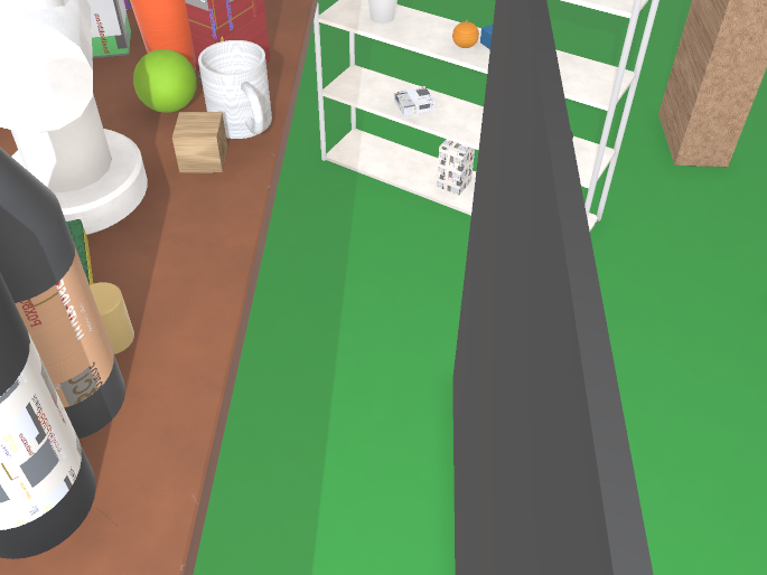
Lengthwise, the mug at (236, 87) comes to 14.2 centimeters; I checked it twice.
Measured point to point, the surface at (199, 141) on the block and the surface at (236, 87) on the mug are 9.6 centimeters apart.
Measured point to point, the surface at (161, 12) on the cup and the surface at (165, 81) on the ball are 11 centimeters apart.
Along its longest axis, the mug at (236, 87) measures 14.2 centimeters.
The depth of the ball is 116.5 centimeters.
